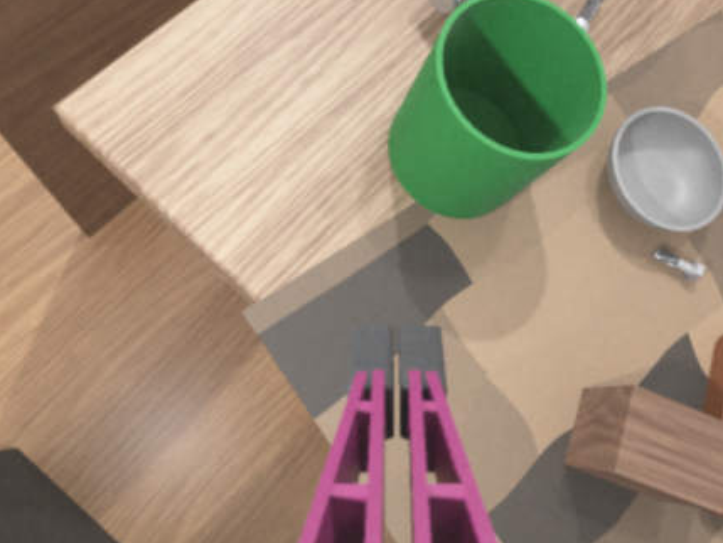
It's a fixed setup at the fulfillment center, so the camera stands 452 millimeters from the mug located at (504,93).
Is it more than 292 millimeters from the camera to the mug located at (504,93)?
Yes.
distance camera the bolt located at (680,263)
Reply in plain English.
The camera depth at the bolt located at (680,263) is 463 millimeters.
